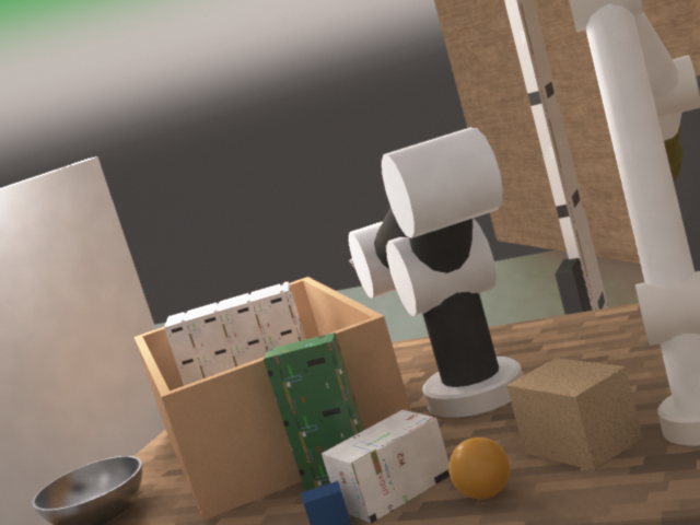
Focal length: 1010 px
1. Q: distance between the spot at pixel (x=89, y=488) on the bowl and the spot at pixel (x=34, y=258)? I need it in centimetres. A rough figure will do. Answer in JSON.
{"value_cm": 46}
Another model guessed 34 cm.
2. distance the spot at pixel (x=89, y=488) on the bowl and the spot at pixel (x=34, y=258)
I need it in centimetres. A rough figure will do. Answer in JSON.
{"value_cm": 46}
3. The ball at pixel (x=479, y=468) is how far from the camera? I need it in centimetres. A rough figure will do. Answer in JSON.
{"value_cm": 108}
